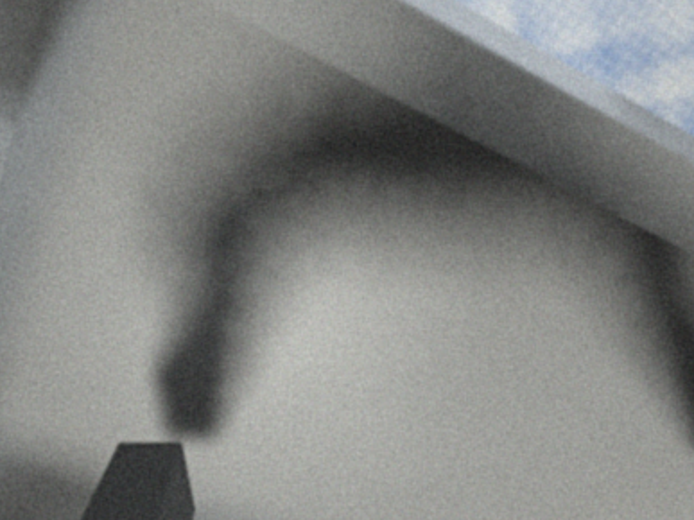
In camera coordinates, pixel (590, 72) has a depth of 0.08 meters.
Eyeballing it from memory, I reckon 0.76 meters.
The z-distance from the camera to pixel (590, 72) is 0.08 meters.
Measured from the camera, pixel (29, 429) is 0.11 meters away.
